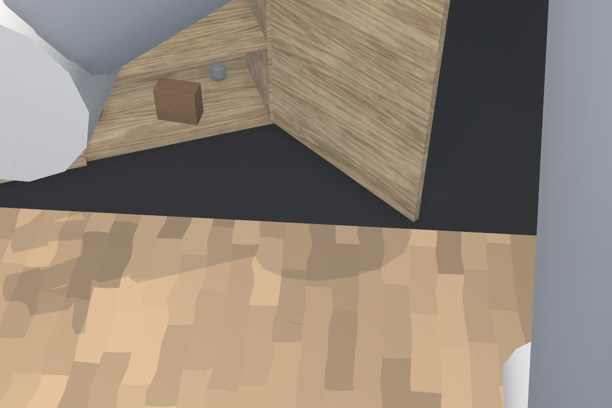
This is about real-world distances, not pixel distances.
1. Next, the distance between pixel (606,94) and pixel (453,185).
My estimate is 1518mm.
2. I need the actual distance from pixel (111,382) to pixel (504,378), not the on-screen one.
roughly 314mm
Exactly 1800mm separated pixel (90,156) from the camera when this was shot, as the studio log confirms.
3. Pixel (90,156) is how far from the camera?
According to the information above, 1800mm.
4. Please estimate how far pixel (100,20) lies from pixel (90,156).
1543mm
